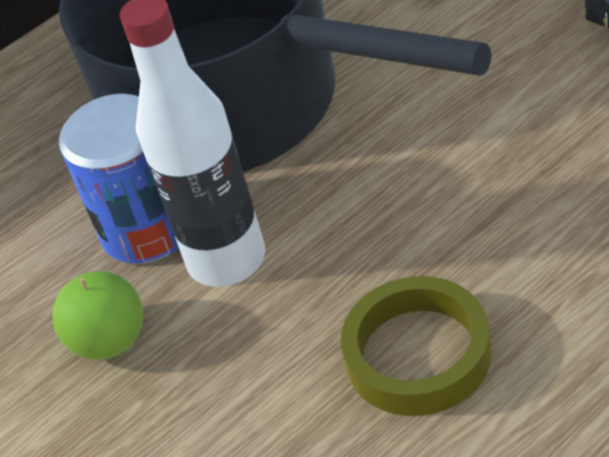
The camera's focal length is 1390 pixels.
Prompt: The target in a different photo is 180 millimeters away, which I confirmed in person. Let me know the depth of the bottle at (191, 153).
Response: 908 millimeters

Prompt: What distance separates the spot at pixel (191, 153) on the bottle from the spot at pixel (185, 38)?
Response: 314 millimeters

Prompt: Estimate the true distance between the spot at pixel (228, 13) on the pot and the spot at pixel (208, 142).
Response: 322 millimeters

